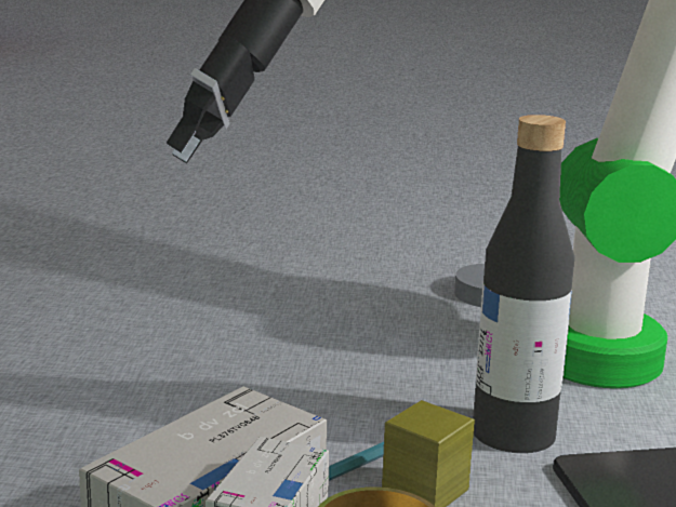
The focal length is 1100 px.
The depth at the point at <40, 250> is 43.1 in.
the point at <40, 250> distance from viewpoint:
43.1 in.
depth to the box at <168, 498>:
21.5 in.
